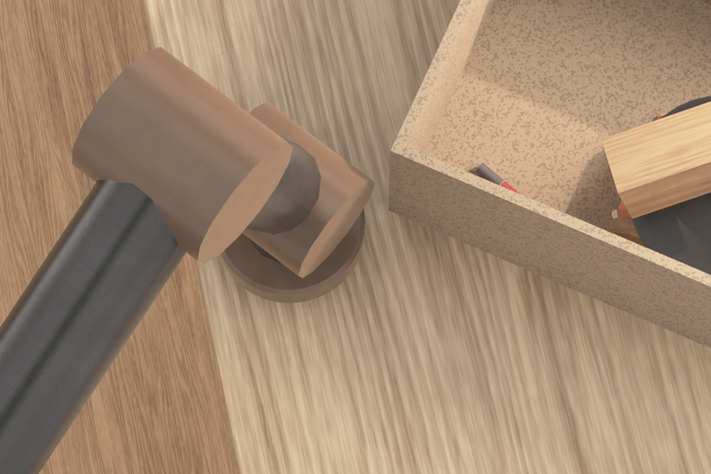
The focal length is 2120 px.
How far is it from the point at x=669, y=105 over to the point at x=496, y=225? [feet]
Approximately 0.7 ft
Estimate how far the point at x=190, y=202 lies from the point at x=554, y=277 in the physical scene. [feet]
Approximately 1.8 ft
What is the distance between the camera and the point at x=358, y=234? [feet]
Approximately 5.9 ft
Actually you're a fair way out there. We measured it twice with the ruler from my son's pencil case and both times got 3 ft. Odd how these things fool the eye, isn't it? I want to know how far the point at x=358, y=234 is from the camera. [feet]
3 ft
